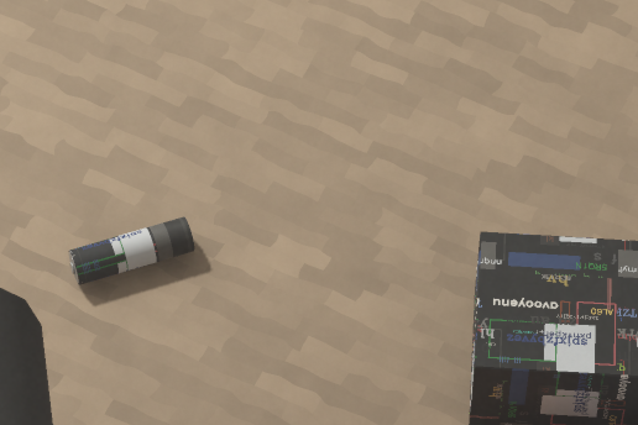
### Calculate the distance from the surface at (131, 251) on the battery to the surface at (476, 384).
~0.7 feet.

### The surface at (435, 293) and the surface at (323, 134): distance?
~0.4 feet.

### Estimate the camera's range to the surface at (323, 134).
~5.7 feet.

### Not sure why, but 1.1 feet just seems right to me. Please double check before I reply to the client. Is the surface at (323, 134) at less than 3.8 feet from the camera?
No.

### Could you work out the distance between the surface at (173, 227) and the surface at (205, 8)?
~0.6 feet.

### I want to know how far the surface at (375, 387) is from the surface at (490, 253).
~0.3 feet.

